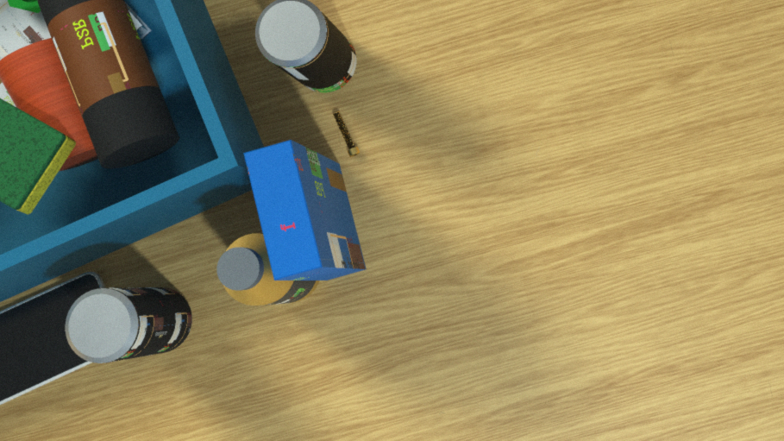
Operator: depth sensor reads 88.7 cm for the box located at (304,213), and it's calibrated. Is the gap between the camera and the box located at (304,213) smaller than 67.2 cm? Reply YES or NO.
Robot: NO.
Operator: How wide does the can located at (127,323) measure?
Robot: 5.3 cm.
